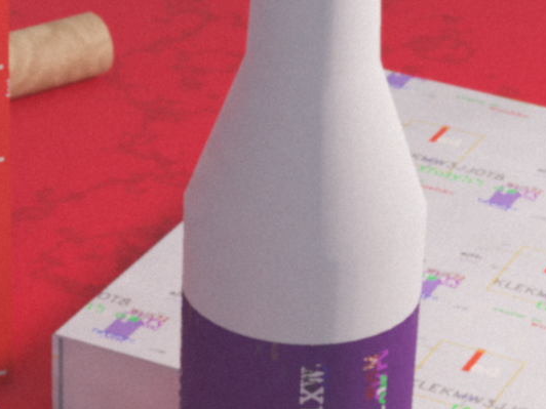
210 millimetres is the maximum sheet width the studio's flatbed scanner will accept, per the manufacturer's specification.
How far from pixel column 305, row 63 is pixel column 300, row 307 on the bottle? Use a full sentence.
Going straight from pixel column 300, row 307 on the bottle to pixel column 305, row 63 covers 59 millimetres.

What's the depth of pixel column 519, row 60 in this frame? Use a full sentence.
Pixel column 519, row 60 is at a depth of 1070 millimetres.

